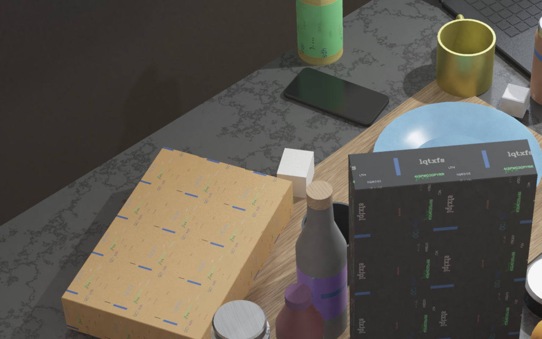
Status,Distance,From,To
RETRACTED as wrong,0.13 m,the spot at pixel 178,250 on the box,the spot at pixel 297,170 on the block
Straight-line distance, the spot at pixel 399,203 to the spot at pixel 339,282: 0.2 m.
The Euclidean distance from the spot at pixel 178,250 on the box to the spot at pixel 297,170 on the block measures 0.21 m.
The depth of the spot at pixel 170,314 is 1.82 m.
